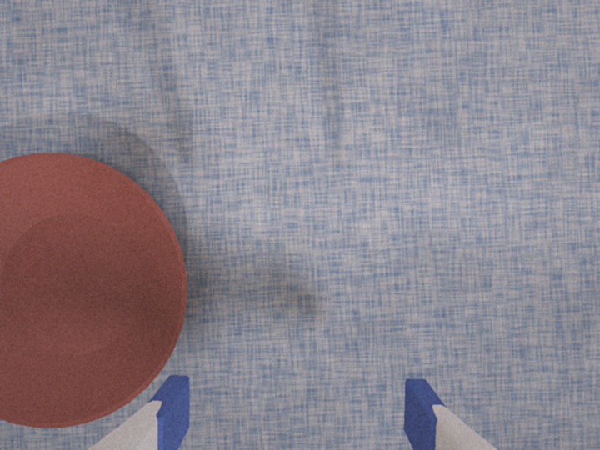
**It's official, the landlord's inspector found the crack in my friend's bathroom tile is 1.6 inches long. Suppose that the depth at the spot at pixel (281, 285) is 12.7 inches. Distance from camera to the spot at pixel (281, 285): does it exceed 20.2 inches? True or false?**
false

